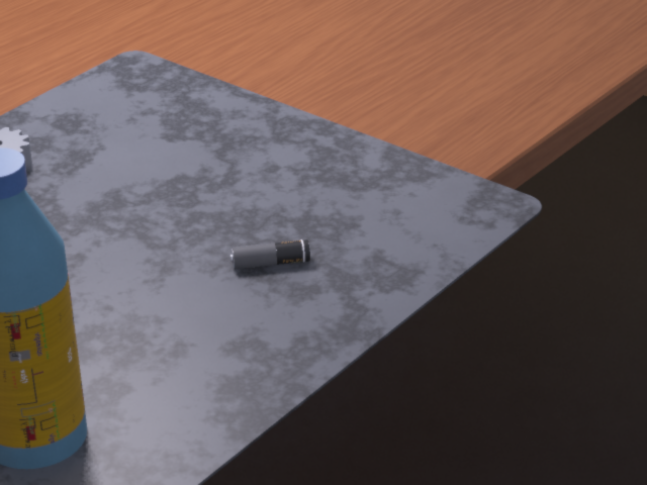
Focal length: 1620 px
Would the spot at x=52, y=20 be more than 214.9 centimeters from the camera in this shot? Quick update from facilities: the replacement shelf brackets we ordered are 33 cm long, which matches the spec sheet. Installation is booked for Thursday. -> no
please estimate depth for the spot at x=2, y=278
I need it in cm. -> 82 centimeters
